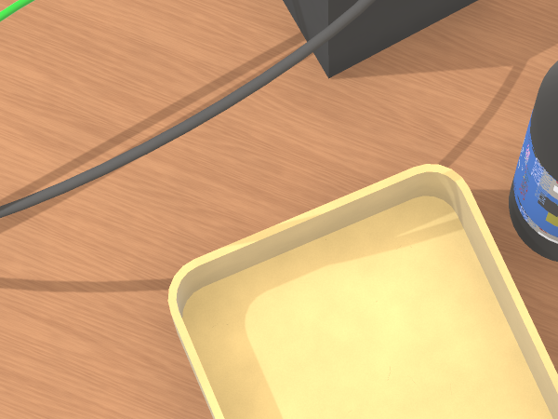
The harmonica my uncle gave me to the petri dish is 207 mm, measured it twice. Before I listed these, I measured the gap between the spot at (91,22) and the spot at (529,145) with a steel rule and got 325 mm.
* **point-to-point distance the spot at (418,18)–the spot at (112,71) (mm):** 197
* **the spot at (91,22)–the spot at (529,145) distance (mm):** 325
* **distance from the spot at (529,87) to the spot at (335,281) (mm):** 177
